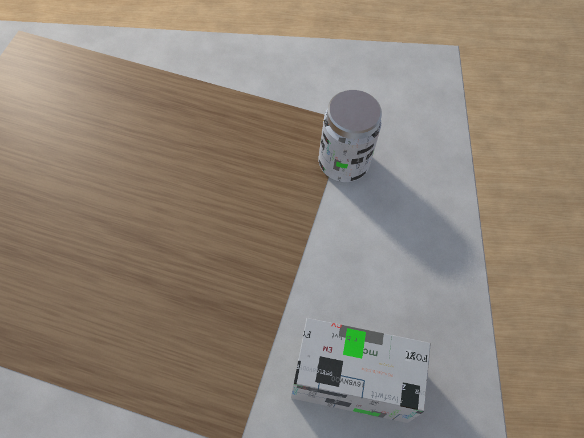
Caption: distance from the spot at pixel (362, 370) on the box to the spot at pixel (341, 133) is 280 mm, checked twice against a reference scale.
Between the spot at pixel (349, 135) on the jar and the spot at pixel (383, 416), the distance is 326 mm.
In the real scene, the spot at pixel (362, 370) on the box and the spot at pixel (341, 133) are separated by 280 mm, point to point.
